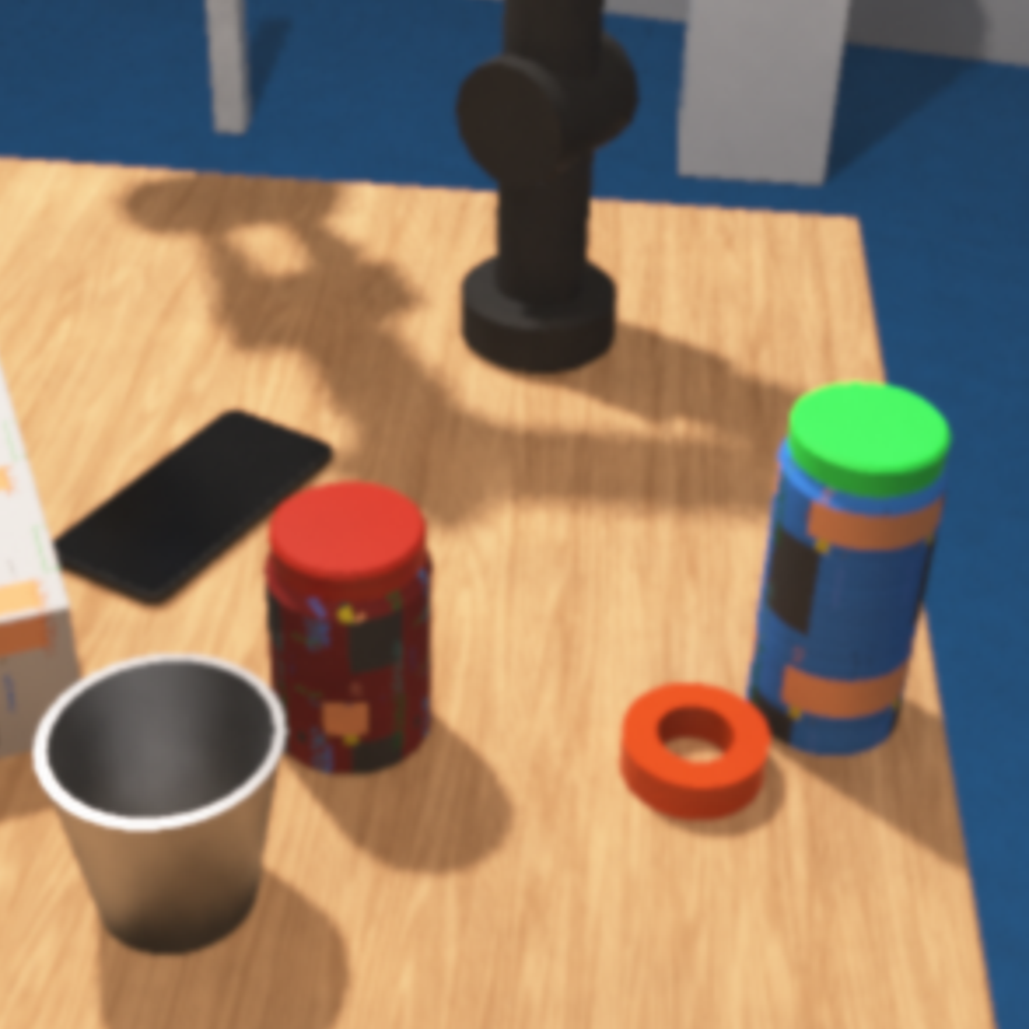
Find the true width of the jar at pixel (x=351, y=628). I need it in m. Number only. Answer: 0.062
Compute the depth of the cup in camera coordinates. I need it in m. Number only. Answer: 0.66
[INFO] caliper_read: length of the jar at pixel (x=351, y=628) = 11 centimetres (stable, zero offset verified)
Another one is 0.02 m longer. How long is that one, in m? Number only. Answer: 0.13
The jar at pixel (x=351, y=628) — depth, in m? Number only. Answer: 0.624
